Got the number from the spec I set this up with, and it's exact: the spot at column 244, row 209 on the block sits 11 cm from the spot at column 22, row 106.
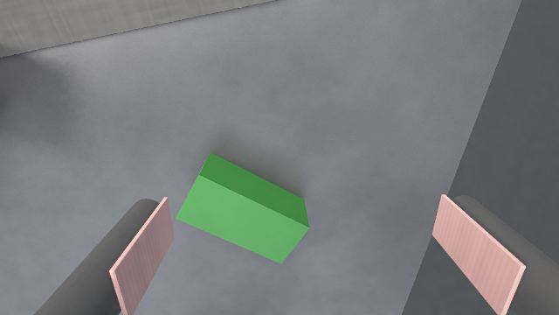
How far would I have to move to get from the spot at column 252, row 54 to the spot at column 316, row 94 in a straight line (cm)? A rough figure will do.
3 cm.
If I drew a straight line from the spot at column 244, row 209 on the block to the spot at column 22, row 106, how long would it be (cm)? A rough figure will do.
11 cm.
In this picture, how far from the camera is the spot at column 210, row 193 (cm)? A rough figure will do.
12 cm.
